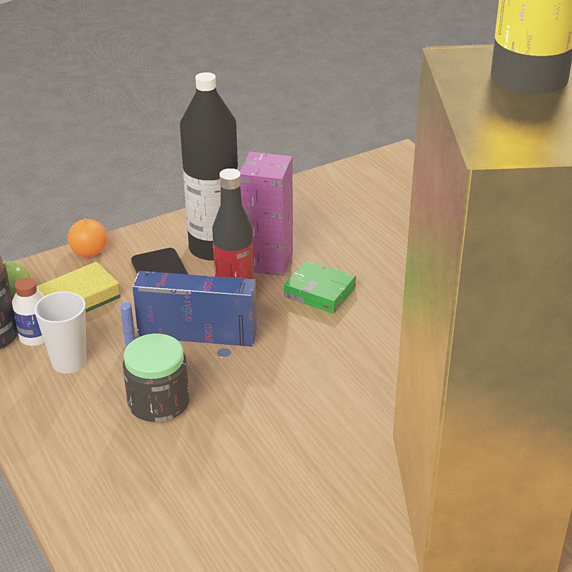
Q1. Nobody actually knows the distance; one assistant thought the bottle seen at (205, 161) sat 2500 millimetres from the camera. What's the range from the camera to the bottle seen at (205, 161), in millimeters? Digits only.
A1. 1674

